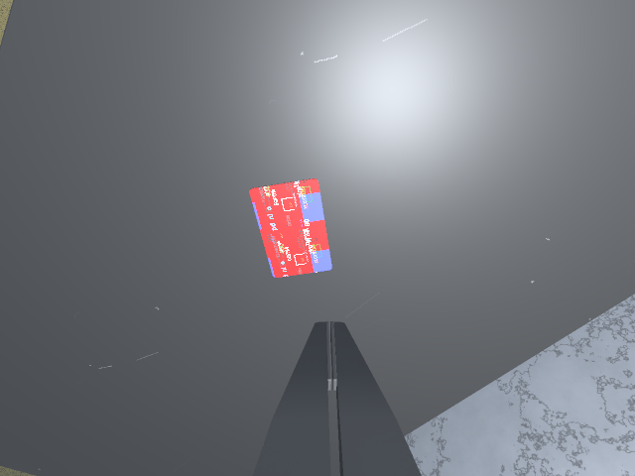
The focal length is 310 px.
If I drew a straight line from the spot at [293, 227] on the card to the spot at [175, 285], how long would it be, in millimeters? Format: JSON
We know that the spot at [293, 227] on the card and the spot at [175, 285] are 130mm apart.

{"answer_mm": 130}

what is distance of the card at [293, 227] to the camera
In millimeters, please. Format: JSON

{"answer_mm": 271}

